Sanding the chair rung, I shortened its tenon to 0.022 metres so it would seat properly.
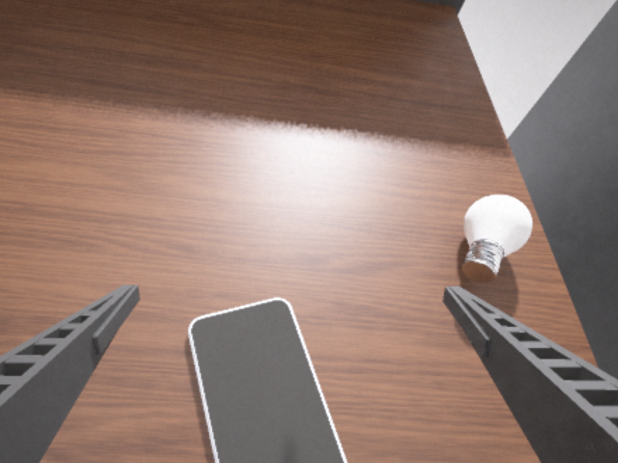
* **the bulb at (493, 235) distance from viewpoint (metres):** 0.326
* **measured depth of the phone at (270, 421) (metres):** 0.245
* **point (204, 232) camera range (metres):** 0.325
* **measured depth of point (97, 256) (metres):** 0.295
